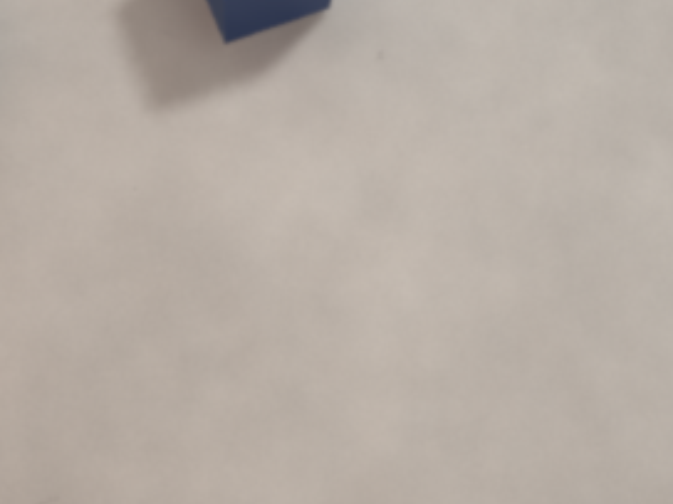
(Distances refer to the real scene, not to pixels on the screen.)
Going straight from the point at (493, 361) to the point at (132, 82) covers 11.5 cm.
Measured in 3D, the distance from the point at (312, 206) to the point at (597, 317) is 7.6 cm.
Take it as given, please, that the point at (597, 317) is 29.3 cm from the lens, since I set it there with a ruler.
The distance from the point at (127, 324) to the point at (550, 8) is 14 cm.
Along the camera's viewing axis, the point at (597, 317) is 29.3 cm out.
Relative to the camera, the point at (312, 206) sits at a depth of 29.3 cm.
